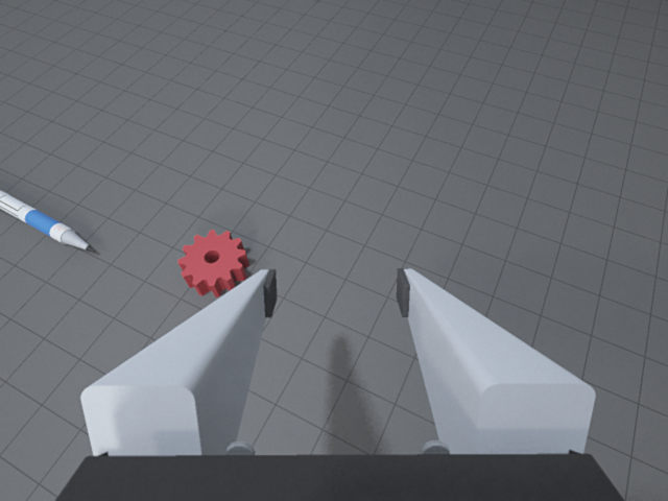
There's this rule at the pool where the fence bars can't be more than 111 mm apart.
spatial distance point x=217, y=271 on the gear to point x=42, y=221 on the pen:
129 mm
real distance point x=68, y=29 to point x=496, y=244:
445 mm
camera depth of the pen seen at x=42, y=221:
291 mm
